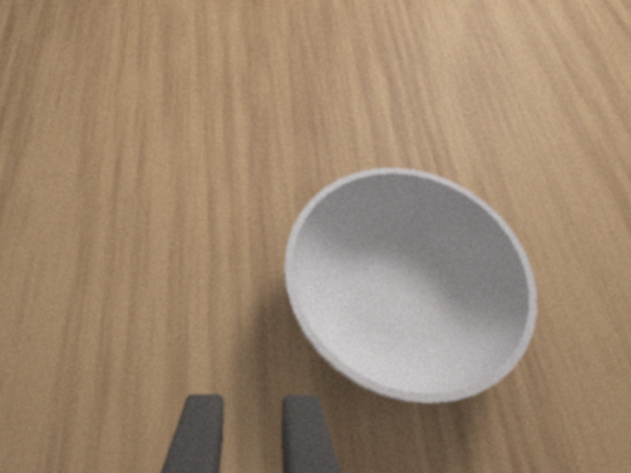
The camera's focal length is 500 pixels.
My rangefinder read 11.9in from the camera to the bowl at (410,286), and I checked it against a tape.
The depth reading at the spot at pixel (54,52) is 14.3in.
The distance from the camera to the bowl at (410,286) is 11.9in.
